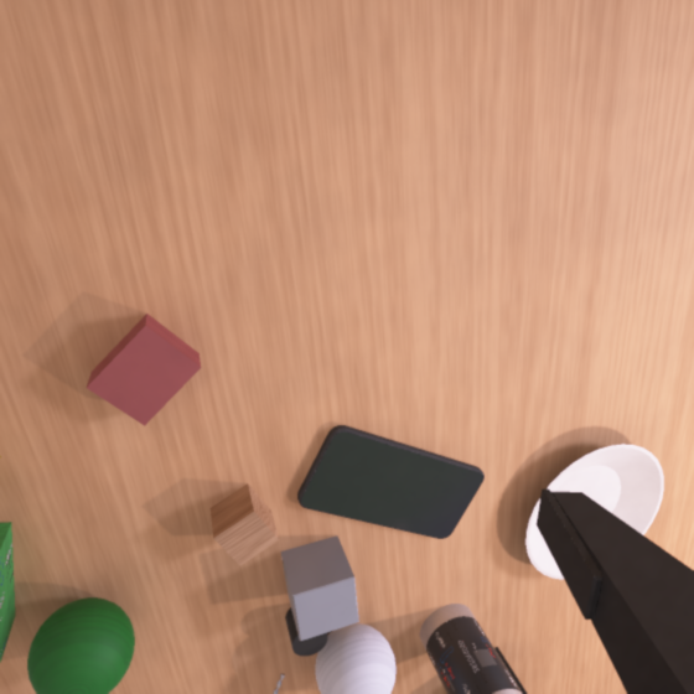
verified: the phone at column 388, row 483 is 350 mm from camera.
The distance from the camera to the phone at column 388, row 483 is 350 mm.
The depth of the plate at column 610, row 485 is 420 mm.
